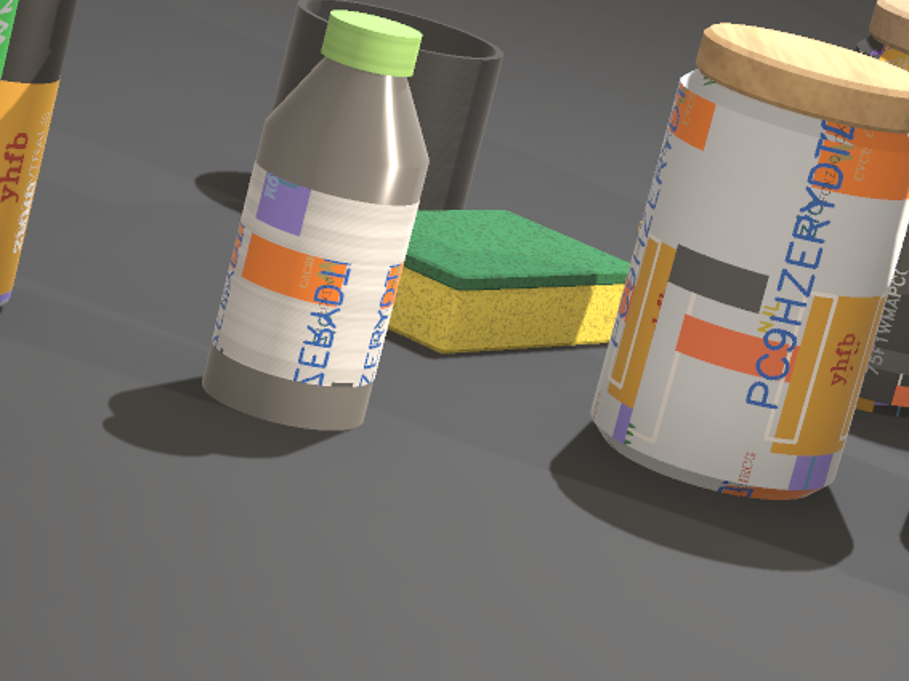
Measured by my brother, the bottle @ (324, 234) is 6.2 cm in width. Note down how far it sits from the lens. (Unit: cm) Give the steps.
Physical span = 6.2 cm (from the question)
Edge pixels: (245, 199), (409, 240)
Span in the image = √((409 - 245)² + (240 - 199)²) = 169 px
Focal length ≈ 3340 px
Distance = focal length · physical span / span in the image = 3340 · 6.2 / 169 = 122.5 cm
